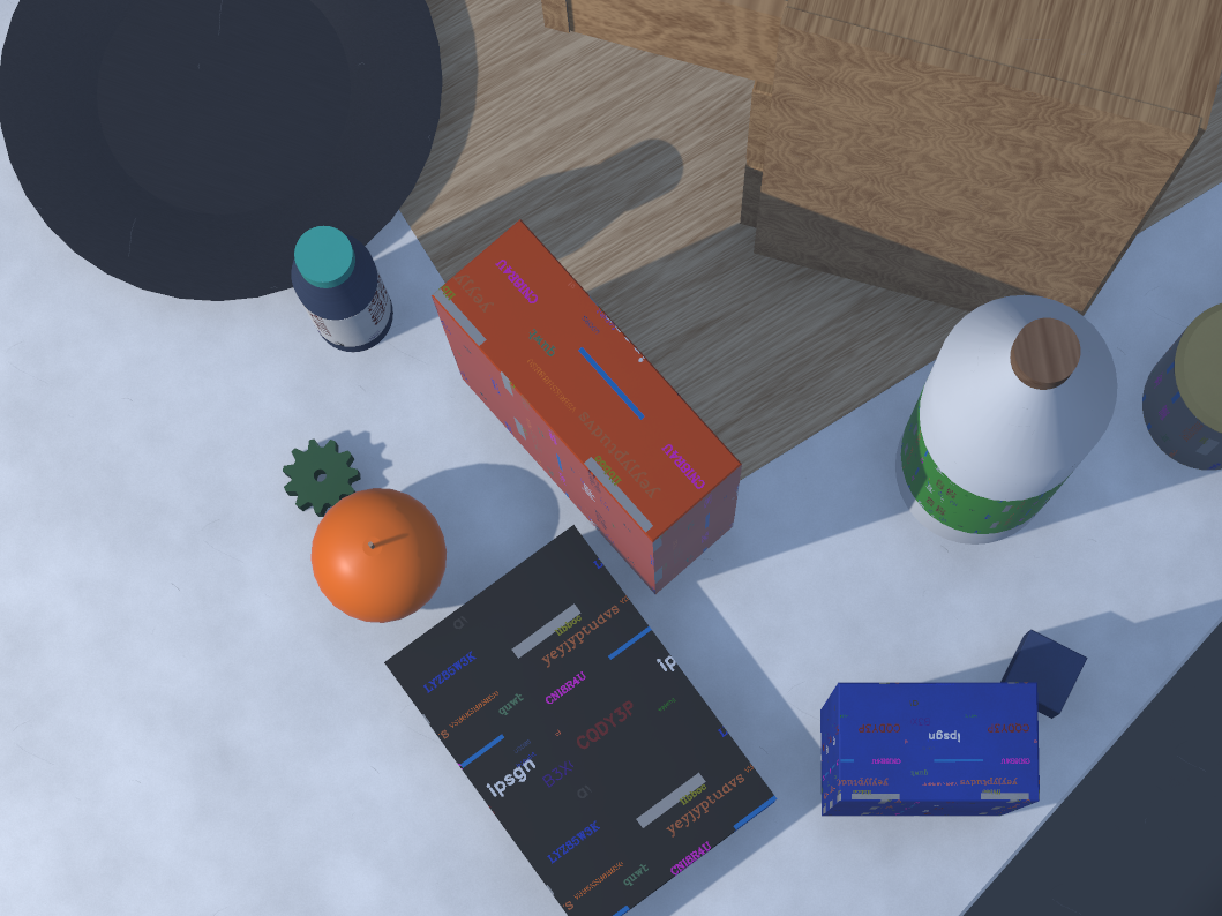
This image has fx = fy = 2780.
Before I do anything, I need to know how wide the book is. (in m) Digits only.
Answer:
0.13
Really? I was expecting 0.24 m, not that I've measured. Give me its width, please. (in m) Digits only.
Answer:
0.13
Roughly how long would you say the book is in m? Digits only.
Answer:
0.19
